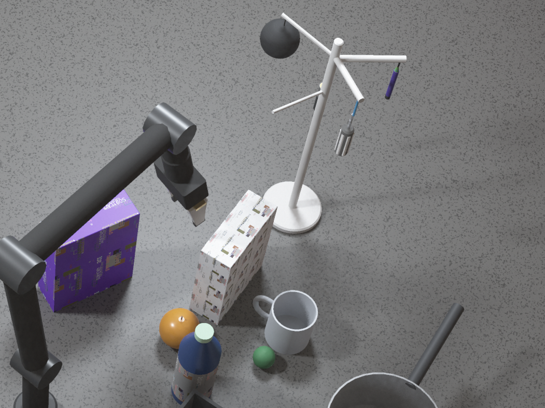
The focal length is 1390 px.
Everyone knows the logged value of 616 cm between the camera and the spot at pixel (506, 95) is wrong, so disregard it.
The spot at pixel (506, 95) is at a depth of 287 cm.
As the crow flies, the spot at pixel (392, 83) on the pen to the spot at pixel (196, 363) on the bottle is 57 cm.
